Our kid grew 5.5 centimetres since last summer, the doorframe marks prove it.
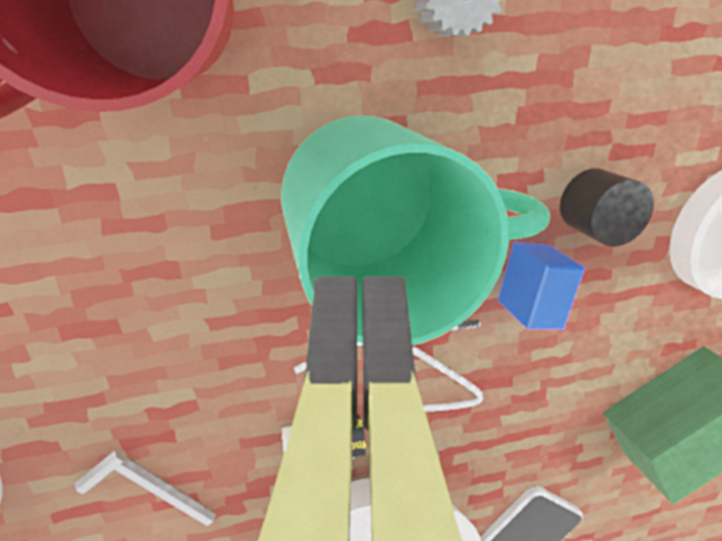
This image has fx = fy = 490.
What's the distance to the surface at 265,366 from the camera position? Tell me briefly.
About 29.6 centimetres from the camera.
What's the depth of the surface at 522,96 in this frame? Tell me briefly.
It's 26.3 centimetres away.
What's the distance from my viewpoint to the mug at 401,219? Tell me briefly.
Depth: 27.2 centimetres.
